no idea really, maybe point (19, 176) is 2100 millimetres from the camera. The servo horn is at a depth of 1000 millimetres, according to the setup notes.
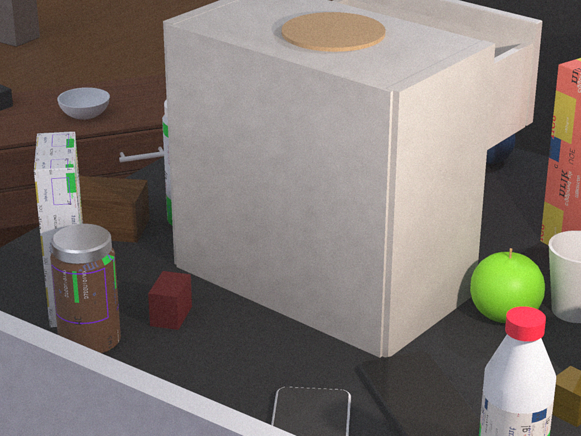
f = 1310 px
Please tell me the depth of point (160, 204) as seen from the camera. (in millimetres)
1563 millimetres

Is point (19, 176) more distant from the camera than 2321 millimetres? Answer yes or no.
yes

